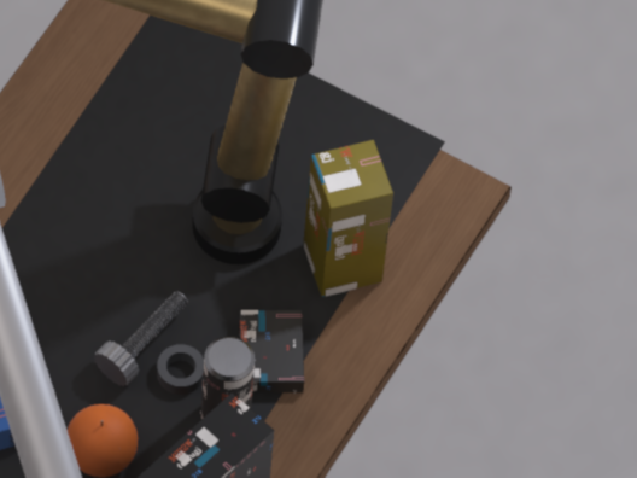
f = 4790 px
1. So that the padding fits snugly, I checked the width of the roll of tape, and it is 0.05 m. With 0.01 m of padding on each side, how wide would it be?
0.07 m
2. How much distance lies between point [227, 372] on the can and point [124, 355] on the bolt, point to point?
approx. 0.16 m
